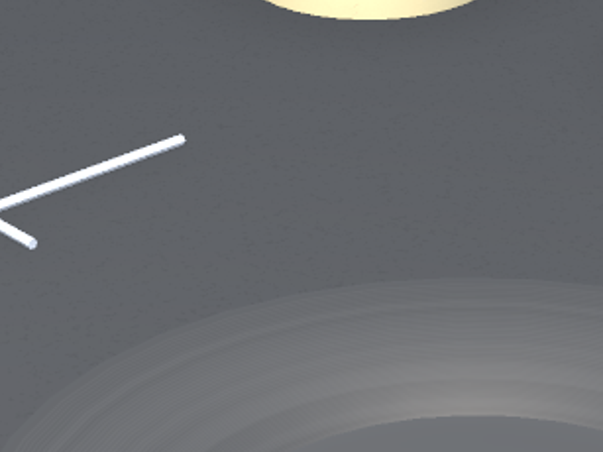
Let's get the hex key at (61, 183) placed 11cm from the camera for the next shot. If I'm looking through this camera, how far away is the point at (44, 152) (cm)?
approximately 98cm
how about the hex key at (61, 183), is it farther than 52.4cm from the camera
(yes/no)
yes
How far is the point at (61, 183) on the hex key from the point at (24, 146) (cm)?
approximately 3.3cm
